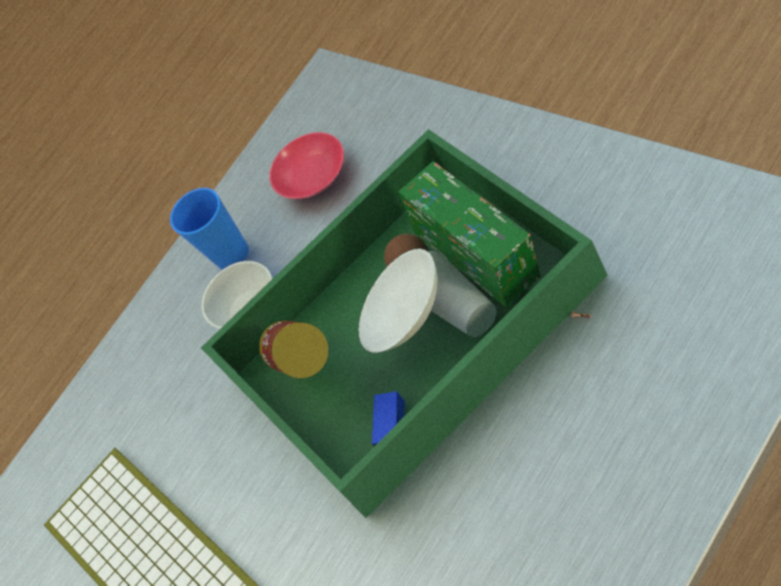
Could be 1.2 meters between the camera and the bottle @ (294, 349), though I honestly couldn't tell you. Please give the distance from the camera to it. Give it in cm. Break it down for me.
Actual span ≈ 5.8 cm
Edge pixels: (285, 373), (302, 324)
Apparent span = √((302 - 285)² + (373 - 324)²) = 52 px
Focal length ≈ 1310 px
Distance = focal length × actual span / apparent span = 1310 × 5.8 / 52 = 146.1 cm
